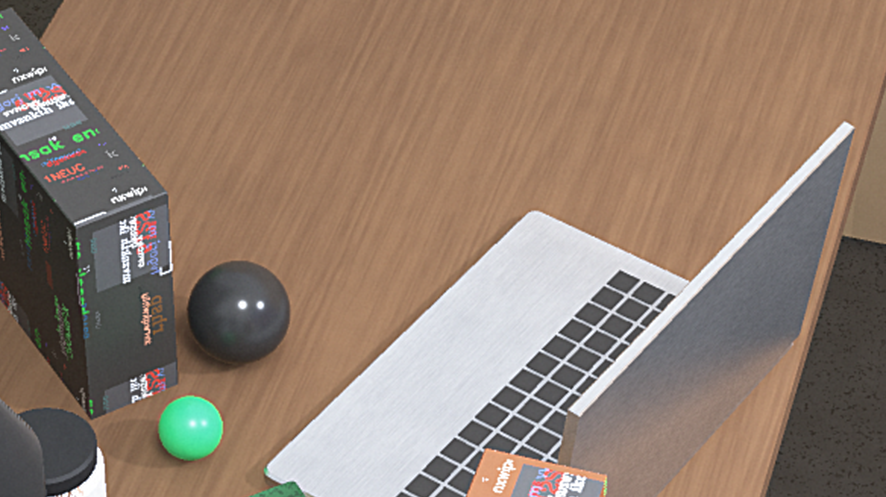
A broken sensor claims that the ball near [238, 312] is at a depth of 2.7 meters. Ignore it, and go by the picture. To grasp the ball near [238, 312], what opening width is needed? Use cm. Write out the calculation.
Distance ≈ 206.5 cm
Edges: (202, 349), (275, 276)
Size in the image = √((275 - 202)² + (349 - 276)²) = 103 px
Focal length ≈ 3250 px
Actual size = distance · size in the image / focal length = 206.5 · 103 / 3250 = 6.5 cm
